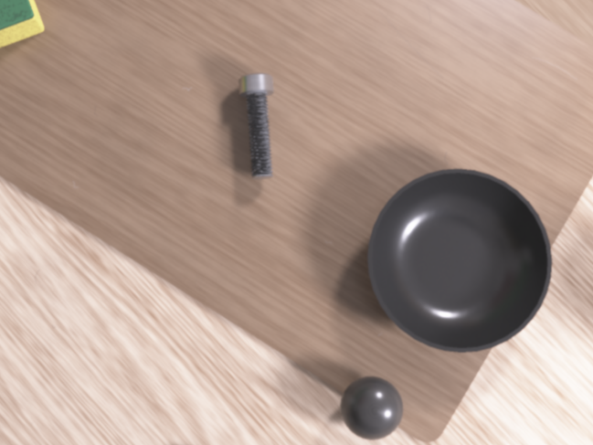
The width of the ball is 4.1 cm.
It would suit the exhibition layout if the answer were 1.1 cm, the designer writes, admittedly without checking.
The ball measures 4.1 cm across.
